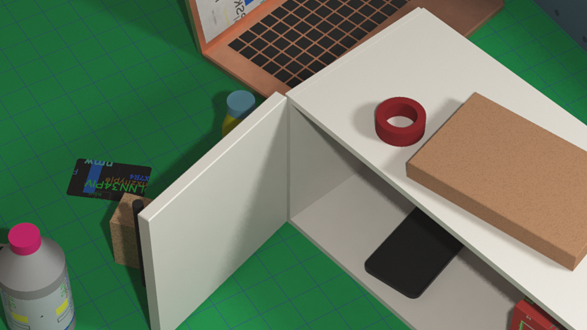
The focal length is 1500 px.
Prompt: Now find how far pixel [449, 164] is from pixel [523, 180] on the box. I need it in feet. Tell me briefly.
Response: About 0.2 feet, straight-line.

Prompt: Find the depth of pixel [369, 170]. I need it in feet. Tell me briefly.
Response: Close to 5.5 feet.

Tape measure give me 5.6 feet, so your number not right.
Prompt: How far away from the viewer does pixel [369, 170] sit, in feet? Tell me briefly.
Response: Based on your figure, 5.6 feet.

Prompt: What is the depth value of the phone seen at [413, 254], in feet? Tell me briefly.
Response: The depth is 5.3 feet.

